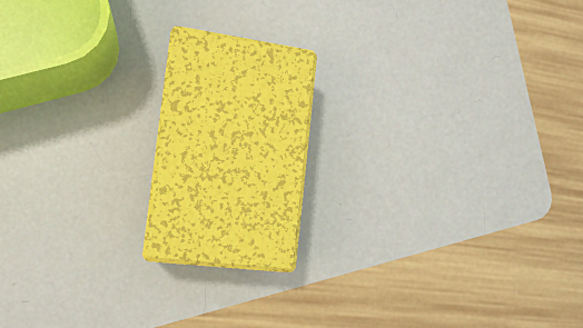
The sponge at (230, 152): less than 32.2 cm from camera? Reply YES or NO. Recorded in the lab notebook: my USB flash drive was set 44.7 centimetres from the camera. YES
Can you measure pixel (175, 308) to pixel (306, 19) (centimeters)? 15.5 cm
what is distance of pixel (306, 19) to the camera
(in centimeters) 27.5 cm
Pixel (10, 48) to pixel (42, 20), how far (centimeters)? 1.8 cm
